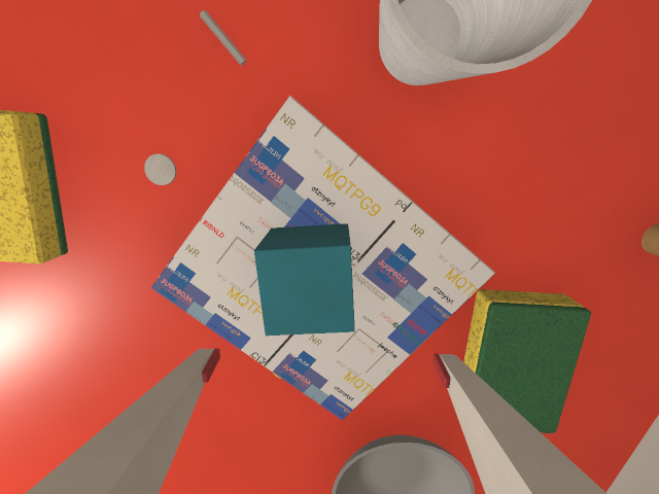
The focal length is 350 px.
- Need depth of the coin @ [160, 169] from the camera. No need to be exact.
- The coin @ [160, 169] sits about 24cm away.
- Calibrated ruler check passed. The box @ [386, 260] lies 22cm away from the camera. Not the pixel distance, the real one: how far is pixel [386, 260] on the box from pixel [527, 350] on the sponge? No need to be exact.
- I get 12cm.
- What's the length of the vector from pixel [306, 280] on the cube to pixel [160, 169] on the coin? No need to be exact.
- 14cm
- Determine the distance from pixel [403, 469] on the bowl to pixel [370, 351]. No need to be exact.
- Straight line: 14cm.
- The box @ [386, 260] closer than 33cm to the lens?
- Yes
